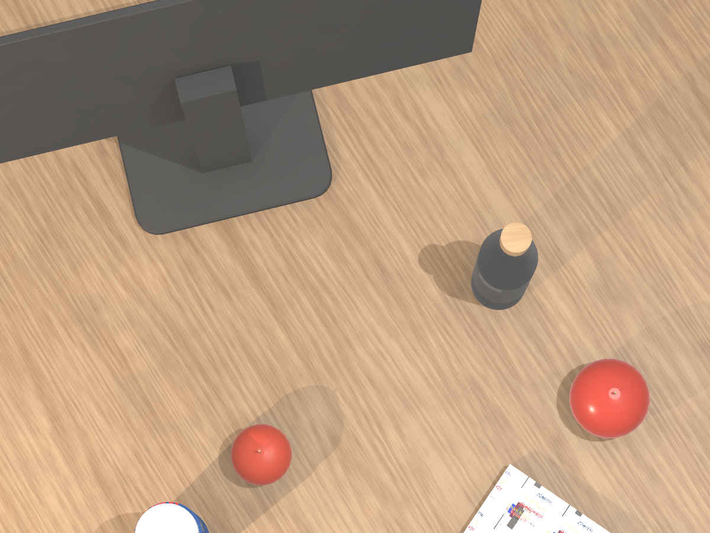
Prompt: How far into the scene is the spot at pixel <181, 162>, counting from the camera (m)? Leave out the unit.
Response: 2.05

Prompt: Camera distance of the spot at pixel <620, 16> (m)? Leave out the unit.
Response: 2.09

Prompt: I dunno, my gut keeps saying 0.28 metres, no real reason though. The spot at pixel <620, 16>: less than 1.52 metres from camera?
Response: no

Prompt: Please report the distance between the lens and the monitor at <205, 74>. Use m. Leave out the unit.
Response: 1.79

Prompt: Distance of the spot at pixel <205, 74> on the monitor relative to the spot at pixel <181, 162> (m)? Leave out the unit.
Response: 0.27

